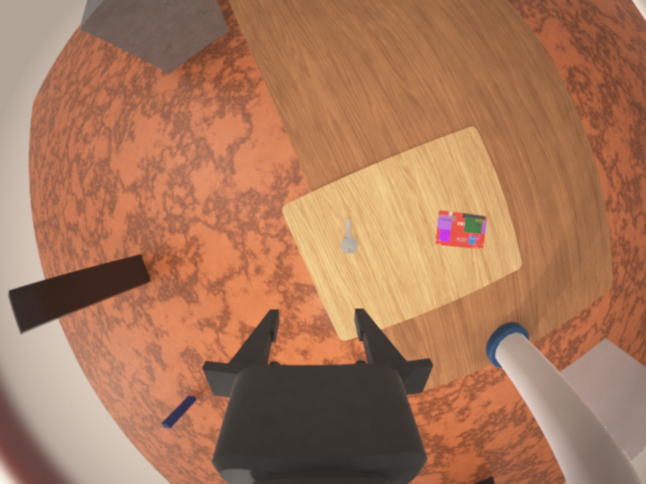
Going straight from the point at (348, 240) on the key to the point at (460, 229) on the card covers 0.18 metres.
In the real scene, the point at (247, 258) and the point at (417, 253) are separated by 1.091 metres, point to point.
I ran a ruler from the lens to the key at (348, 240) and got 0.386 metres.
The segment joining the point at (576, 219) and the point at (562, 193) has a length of 0.065 metres.
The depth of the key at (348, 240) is 0.386 metres.
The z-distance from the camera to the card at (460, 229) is 0.354 metres.
